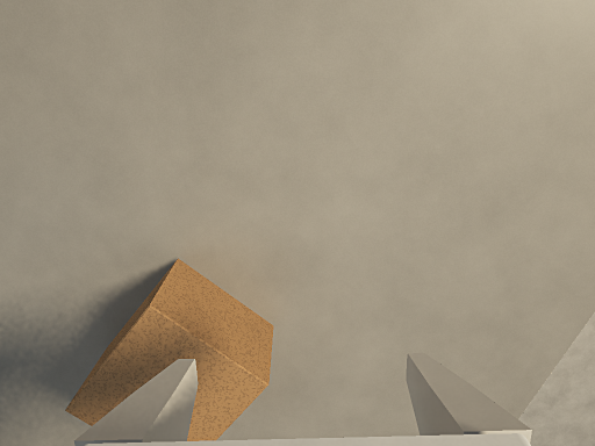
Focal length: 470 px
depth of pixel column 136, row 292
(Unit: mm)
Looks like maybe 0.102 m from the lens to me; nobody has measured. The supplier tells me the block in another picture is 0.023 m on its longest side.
roughly 357 millimeters
